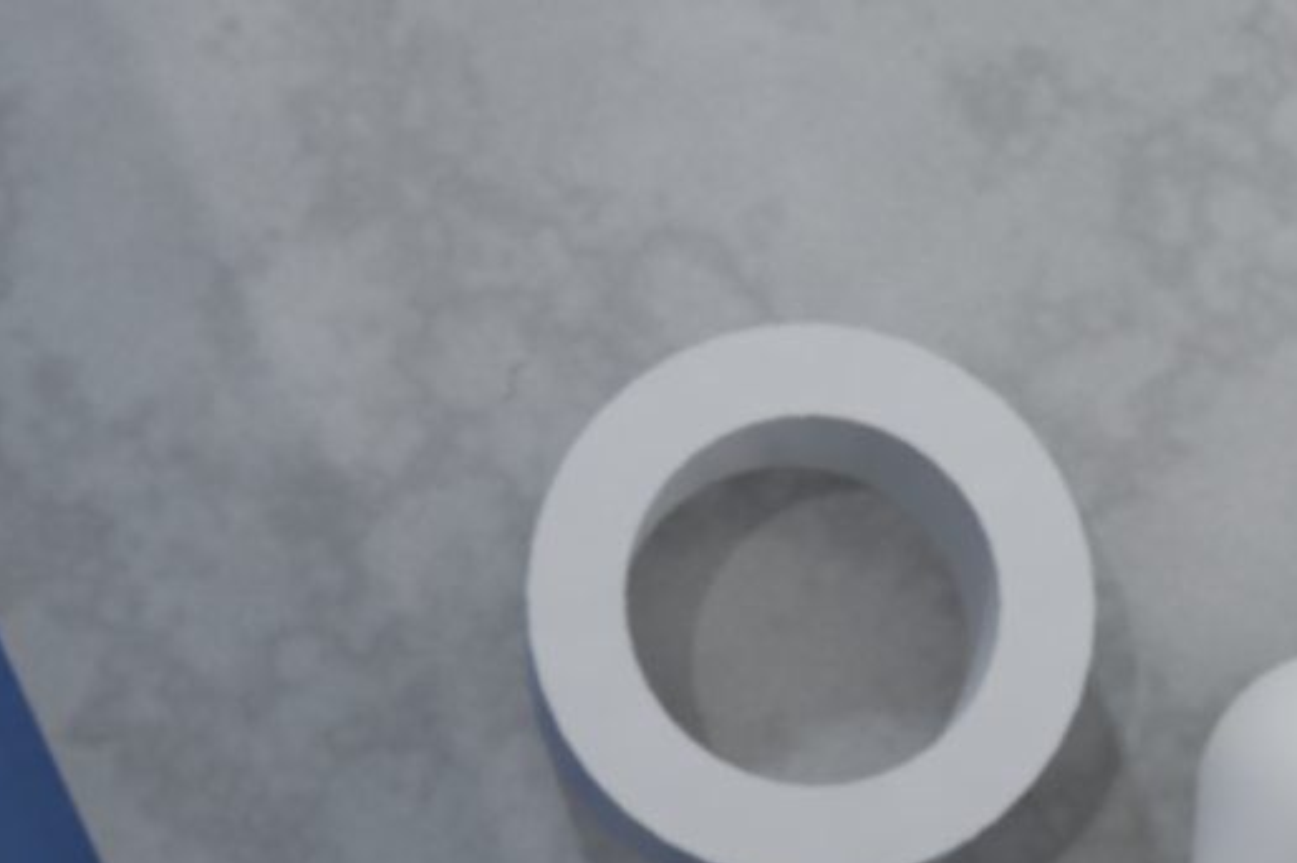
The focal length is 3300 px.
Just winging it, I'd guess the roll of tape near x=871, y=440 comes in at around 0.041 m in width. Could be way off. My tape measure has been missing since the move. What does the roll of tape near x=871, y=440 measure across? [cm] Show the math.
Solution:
Depth: about 28.2 cm
Endpoints: (596, 818), (1006, 407)
Size in pixels = sqrt((1006 - 596)^2 + (818 - 407)^2) = 581 px
Actual size = depth * size in pixels / focal length = 28.2 * 581 / 3300 = 5.0 cm
